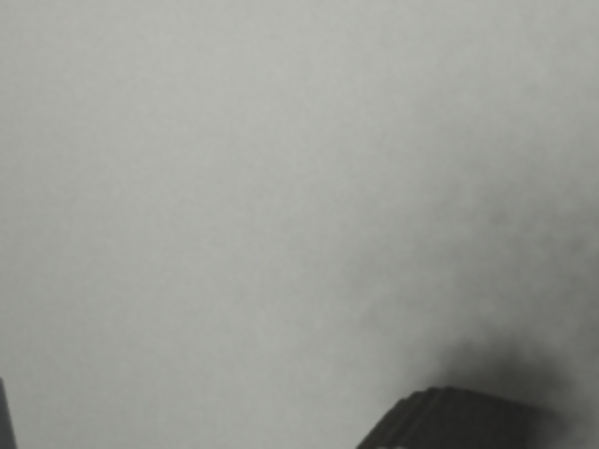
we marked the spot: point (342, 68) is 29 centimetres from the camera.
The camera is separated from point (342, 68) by 29 centimetres.
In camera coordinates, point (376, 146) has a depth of 29.1 centimetres.
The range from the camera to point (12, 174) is 32.6 centimetres.
